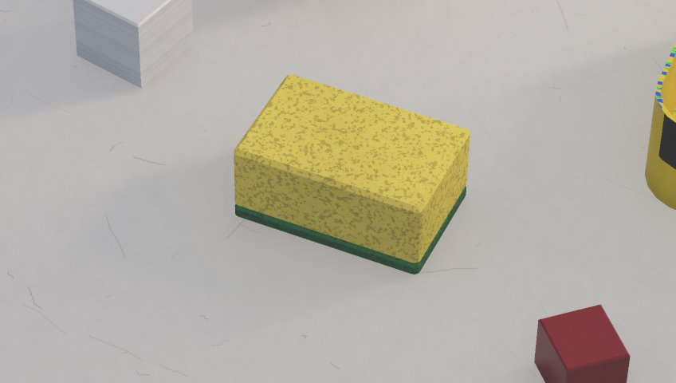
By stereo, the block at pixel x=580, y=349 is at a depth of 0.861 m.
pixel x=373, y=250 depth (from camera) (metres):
0.917
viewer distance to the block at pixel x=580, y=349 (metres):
0.861
